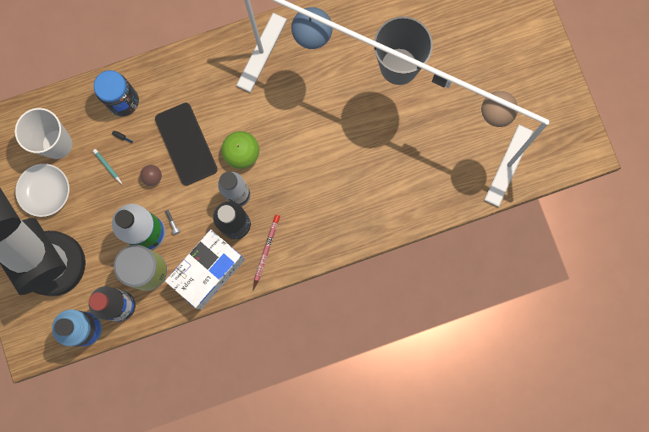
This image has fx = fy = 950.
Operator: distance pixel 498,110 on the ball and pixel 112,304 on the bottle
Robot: 2.4 ft
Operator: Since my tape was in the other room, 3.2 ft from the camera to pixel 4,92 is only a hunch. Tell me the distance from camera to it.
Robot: 9.1 ft
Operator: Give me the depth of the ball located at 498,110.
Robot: 4.8 ft
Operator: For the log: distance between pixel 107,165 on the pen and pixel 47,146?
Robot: 0.4 ft
